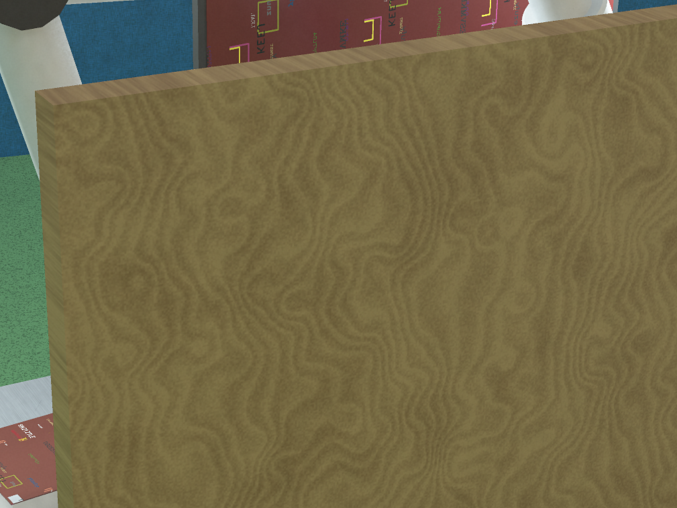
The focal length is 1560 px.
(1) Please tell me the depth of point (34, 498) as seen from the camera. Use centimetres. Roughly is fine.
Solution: 136 cm
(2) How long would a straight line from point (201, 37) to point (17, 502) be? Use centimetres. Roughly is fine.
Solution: 43 cm
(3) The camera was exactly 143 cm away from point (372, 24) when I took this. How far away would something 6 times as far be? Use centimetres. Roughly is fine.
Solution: 858 cm
